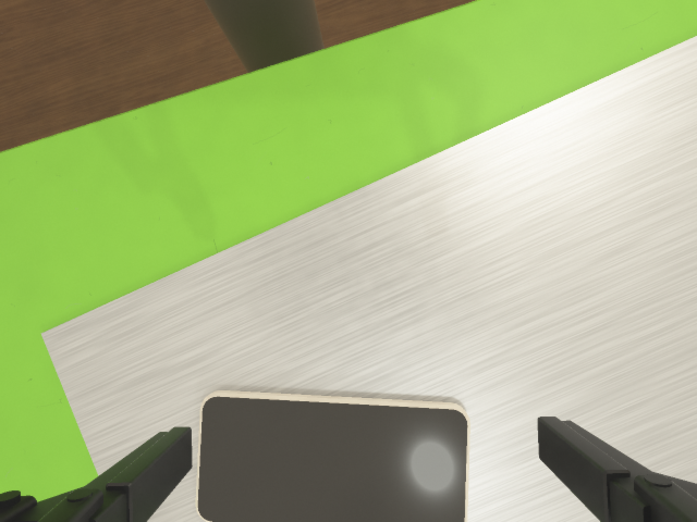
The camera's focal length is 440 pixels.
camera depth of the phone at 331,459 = 25.4 centimetres
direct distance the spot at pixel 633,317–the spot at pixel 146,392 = 29 centimetres
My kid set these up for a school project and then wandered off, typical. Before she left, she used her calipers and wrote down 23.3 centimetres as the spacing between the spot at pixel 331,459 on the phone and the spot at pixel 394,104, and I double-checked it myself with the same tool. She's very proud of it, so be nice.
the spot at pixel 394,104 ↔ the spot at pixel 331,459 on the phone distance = 23.3 centimetres
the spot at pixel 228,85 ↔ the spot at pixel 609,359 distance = 30.7 centimetres
